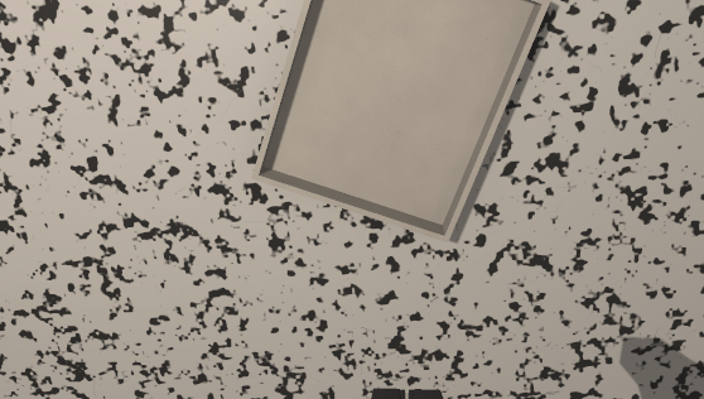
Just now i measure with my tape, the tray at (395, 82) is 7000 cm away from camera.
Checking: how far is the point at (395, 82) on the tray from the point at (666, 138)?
15.4 cm
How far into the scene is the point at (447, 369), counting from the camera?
43.2 cm
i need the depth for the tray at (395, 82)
It looks closer to 36.4 cm, so I'd double-check that 7000 cm.
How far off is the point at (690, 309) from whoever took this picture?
40.8 cm
